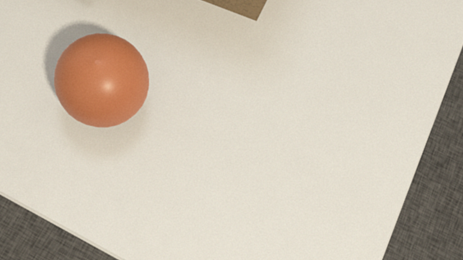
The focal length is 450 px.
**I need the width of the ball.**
Around 5.4 cm.

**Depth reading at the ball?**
Around 24.2 cm.

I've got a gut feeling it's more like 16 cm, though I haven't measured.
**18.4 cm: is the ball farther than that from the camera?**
Yep.

